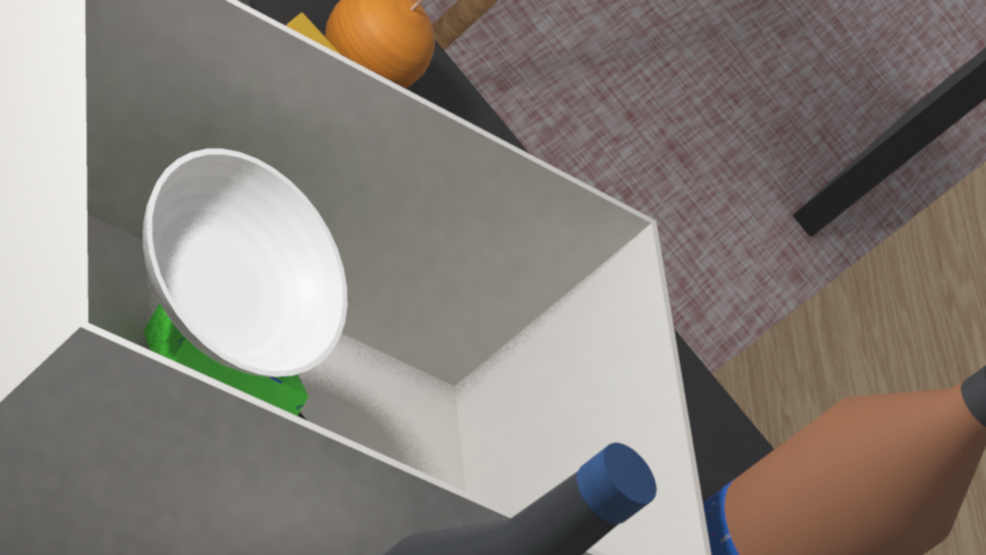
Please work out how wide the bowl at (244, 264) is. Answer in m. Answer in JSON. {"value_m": 0.12}
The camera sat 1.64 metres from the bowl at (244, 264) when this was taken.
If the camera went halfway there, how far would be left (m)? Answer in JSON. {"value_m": 0.82}
